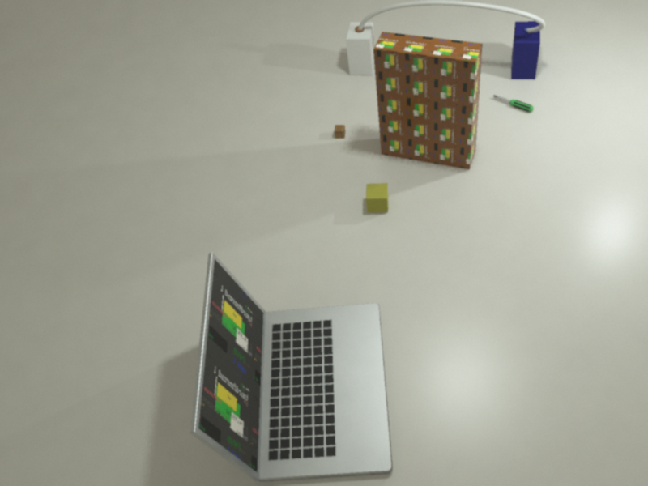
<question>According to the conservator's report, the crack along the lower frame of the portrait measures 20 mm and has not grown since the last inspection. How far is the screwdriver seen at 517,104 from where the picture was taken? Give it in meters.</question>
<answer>1.66</answer>
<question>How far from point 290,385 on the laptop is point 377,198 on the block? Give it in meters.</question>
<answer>0.44</answer>
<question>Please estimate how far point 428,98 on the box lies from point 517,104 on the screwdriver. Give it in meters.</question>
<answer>0.31</answer>
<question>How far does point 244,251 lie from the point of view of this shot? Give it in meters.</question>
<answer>1.5</answer>
